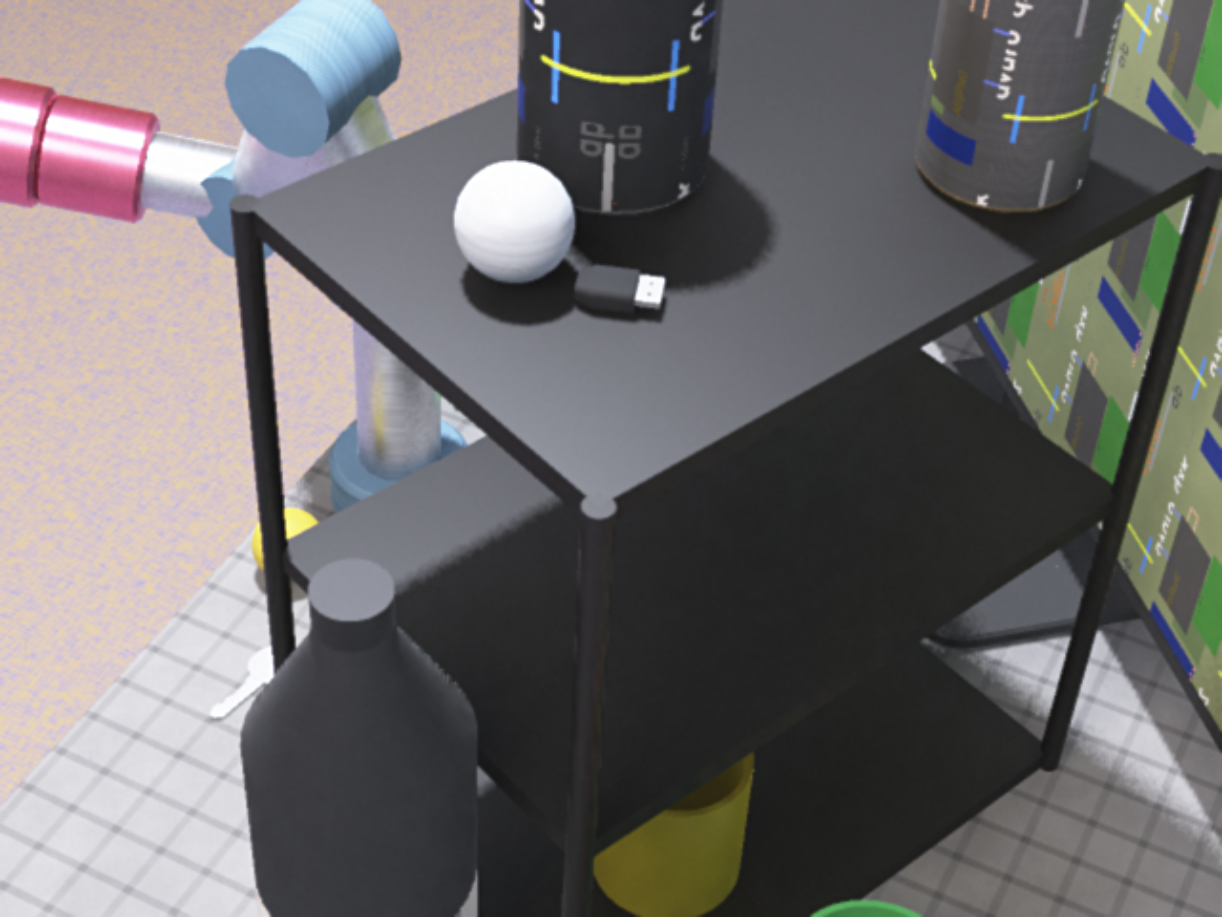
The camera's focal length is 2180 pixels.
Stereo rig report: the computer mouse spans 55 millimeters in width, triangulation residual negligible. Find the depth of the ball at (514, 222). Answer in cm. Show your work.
Real size ≈ 4.2 cm
Opposite edges: (455, 222), (573, 222)
Size in the image = 573 - 455 = 118 px
Distance = focal length * real size / size in the image = 2180 * 4.2 / 118 = 77.6 cm
